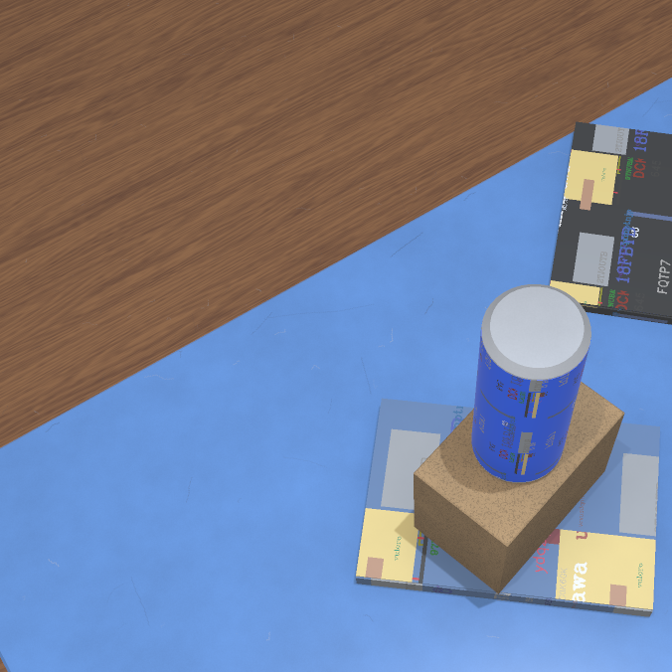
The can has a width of 5cm.
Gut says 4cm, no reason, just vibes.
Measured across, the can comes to 5cm.
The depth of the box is 69cm.
